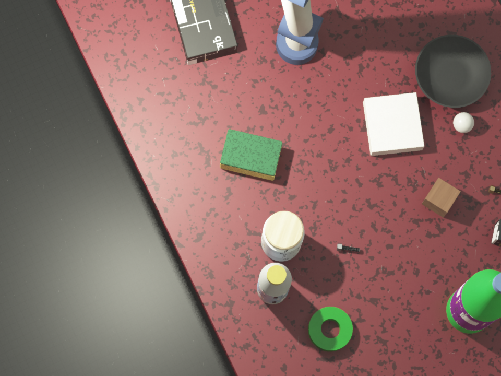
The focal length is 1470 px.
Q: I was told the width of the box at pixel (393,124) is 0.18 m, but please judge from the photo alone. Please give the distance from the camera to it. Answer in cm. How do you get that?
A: Physical span ≈ 9.1 cm
Edge pixels: (367, 127), (420, 120)
Span in the image = √((420 - 367)² + (127 - 120)²) = 53 px
Depth = focal length × physical span / span in the image = 1470 × 9.1 / 53 = 252.4 cm
